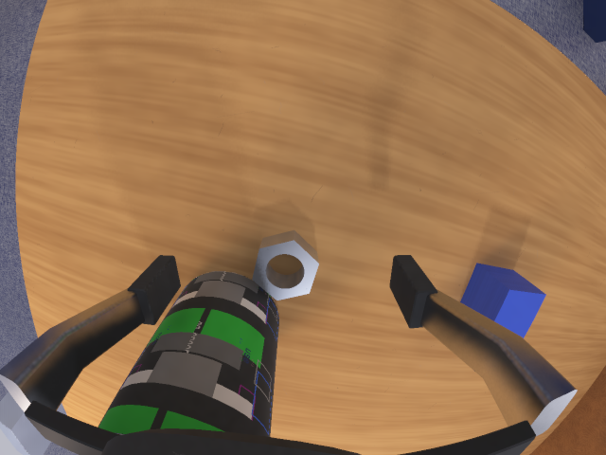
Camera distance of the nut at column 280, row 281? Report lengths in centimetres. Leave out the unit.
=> 16.4
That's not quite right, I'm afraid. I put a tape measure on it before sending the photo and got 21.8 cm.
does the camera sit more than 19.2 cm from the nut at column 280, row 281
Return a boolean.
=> true
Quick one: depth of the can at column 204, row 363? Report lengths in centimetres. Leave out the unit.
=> 12.7
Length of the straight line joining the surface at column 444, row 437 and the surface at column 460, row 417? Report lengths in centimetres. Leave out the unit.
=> 4.9
